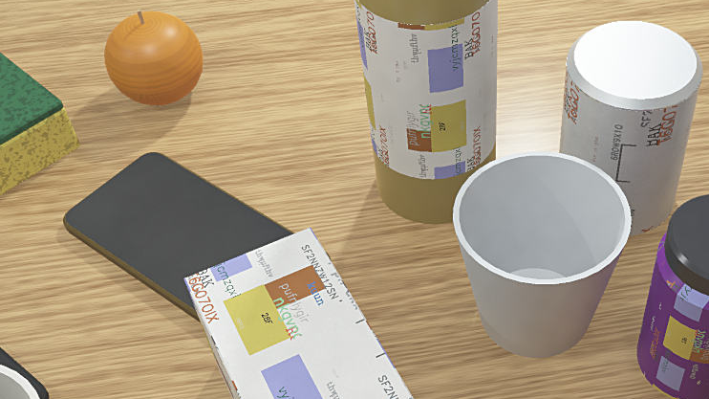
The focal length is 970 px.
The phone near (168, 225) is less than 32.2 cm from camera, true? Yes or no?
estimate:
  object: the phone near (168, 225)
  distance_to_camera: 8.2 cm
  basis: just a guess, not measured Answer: no
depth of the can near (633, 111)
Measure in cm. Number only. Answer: 50.5
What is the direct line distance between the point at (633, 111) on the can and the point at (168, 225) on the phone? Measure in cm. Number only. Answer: 28.6
